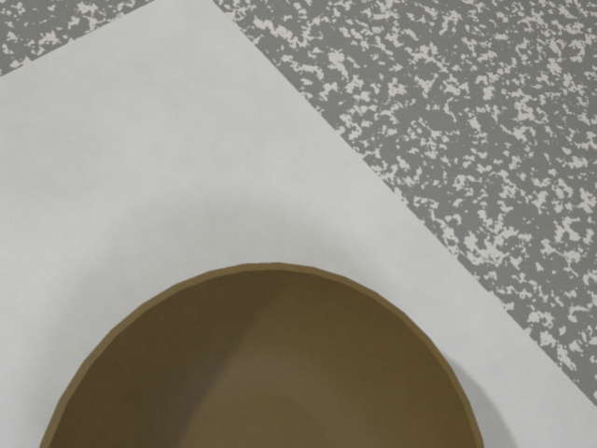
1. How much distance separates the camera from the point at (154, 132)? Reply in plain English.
Roughly 27.3 centimeters.
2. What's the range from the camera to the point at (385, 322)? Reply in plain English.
21 centimeters or so.
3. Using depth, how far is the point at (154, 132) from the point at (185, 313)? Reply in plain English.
roughly 11.3 centimeters
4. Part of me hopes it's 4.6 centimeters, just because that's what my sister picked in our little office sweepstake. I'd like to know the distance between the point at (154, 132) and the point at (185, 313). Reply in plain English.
Just about 11.3 centimeters.
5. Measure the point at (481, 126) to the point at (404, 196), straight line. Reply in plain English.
Close to 7.5 centimeters.
